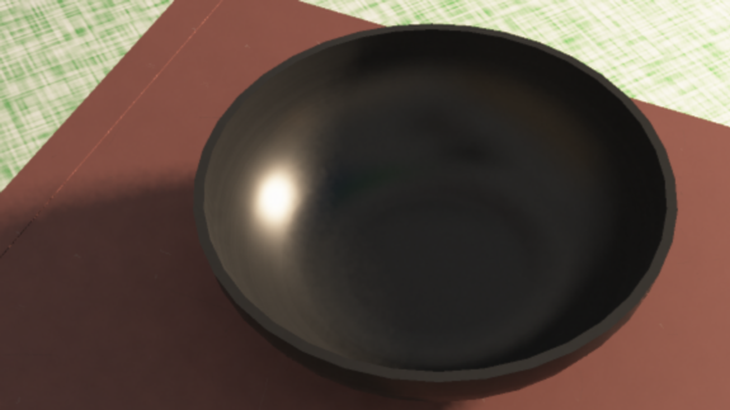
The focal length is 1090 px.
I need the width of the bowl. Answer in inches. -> I'd estimate 5 inches.
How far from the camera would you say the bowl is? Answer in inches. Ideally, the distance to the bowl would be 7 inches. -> Estimated at 14 inches.
